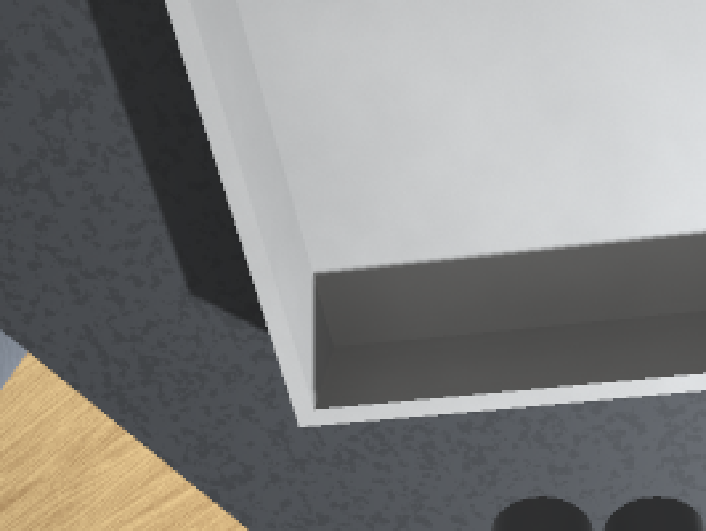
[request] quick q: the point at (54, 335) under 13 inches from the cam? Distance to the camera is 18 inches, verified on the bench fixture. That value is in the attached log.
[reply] No
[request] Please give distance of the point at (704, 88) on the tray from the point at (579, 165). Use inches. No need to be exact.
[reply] 2 inches
